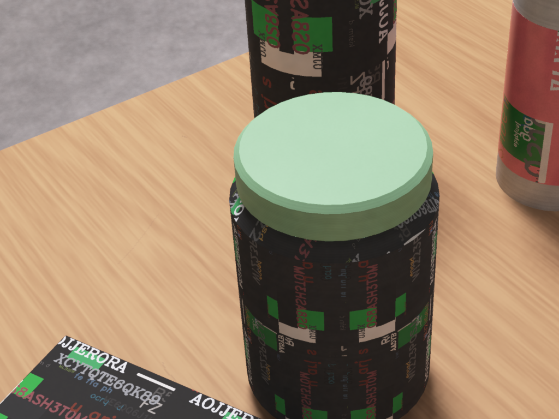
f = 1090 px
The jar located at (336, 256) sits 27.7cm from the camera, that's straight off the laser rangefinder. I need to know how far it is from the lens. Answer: 27.7cm
